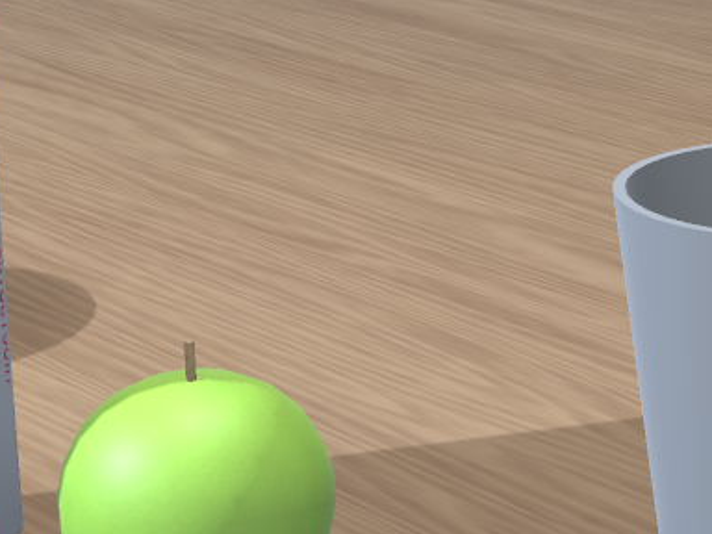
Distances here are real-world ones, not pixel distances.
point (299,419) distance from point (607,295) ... 28 centimetres.
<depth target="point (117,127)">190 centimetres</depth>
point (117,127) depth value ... 190 centimetres.
